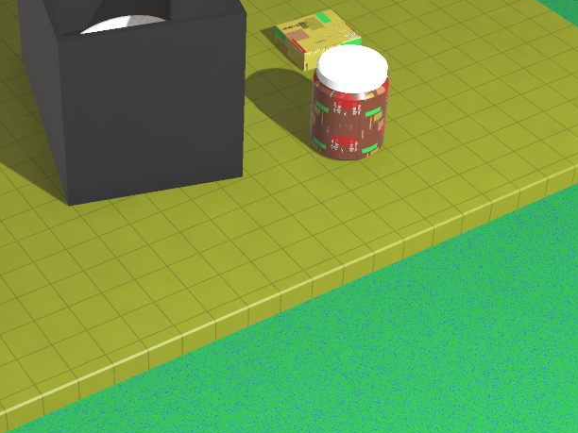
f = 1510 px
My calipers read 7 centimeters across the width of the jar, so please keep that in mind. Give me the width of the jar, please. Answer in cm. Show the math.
True span = 7.0 cm (as stated)
So the width is 7.0 cm.
